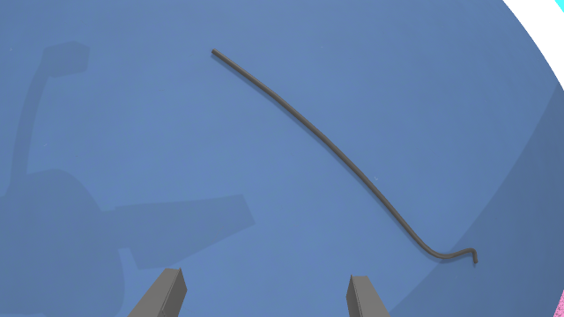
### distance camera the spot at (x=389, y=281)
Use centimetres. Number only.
21.3

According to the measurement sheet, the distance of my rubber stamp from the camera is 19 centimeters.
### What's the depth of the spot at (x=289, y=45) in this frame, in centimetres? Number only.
27.1

